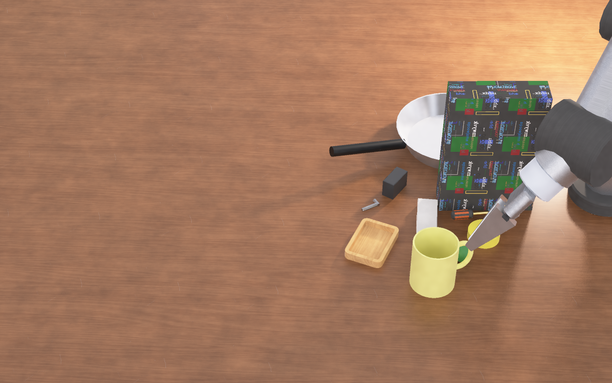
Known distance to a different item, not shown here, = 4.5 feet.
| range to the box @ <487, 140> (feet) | 7.1 |
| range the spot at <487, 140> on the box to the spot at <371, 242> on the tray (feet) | 1 |
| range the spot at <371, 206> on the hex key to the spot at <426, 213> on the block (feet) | 0.4 |
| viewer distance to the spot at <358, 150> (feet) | 7.7 |
